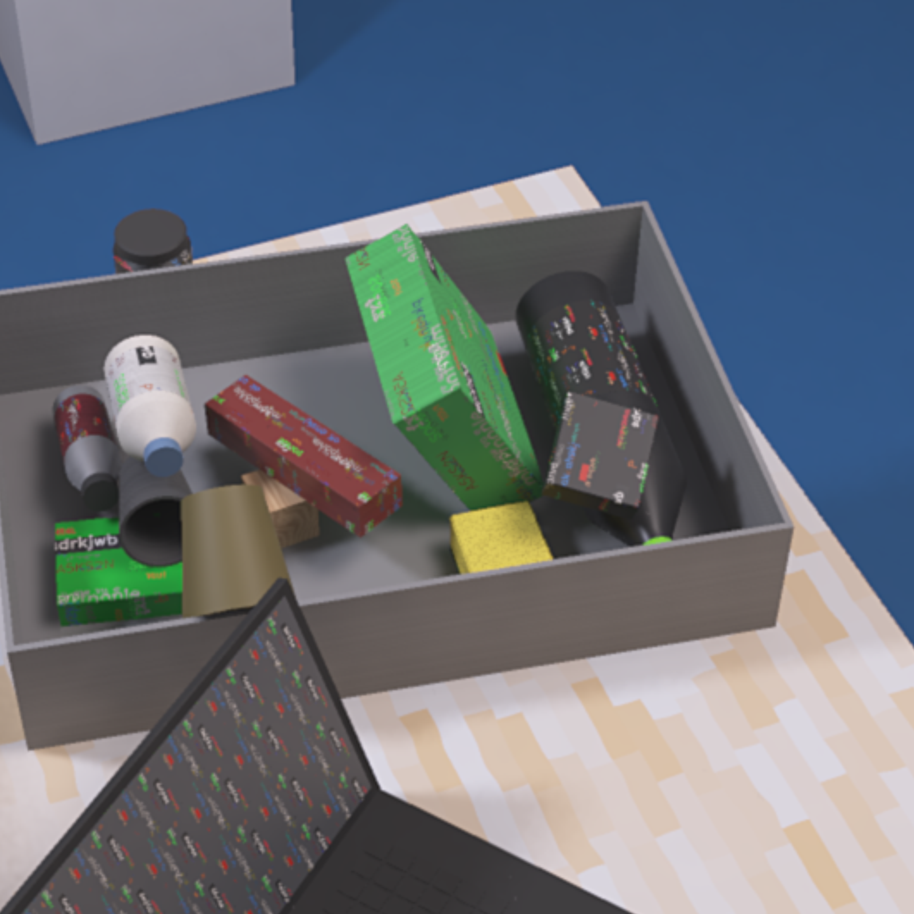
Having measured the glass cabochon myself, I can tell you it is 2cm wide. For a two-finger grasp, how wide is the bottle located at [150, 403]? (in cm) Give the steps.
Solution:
Distance from the camera ~ 173.6 cm
Edges: (114, 415), (188, 397)
Apparent span = sqrt((188 - 114)**2 + (415 - 397)**2) = 76 px
Focal length ~ 2160 px
Physical span = distance from the camera * apparent span / focal length = 173.6 * 76 / 2160 = 6.1 cm
